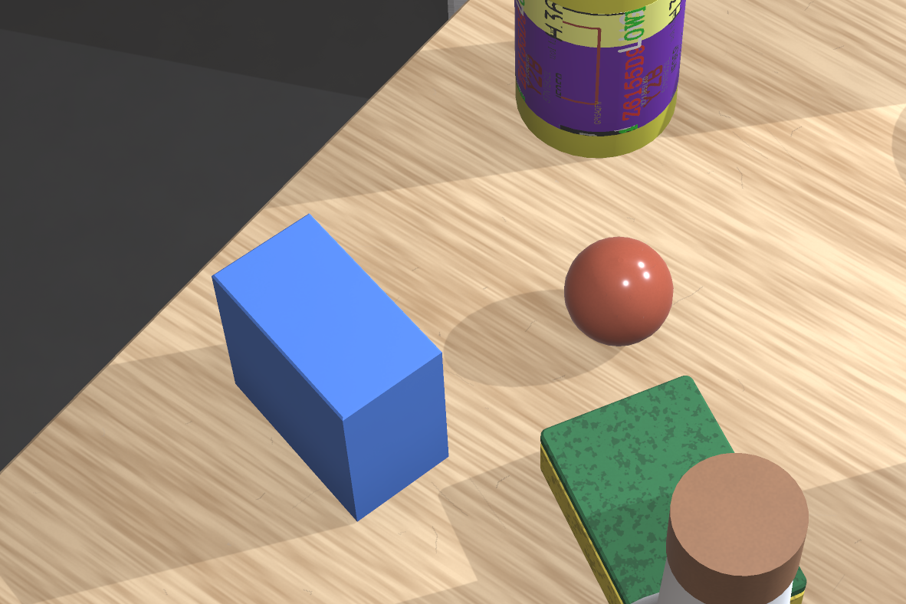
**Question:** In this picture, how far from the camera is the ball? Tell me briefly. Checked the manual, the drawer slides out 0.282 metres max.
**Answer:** Depth: 0.804 metres.

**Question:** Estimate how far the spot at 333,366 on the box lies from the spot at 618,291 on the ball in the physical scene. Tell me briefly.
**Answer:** About 0.123 metres.

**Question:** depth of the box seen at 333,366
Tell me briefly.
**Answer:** Roughly 0.741 metres.

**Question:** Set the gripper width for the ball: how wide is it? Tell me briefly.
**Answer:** Somewhere near 0.042 metres.

